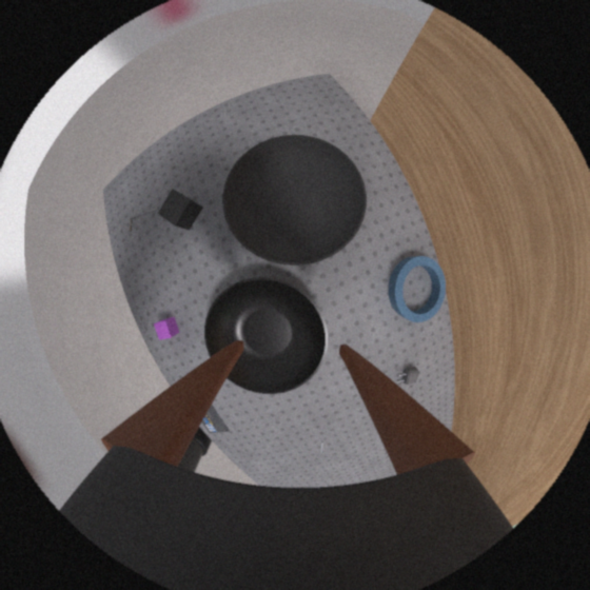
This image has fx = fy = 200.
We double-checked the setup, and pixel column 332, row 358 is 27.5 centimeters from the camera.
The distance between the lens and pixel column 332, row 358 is 27.5 centimeters.
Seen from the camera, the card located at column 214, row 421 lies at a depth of 29.5 centimeters.
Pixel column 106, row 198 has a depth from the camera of 23.4 centimeters.
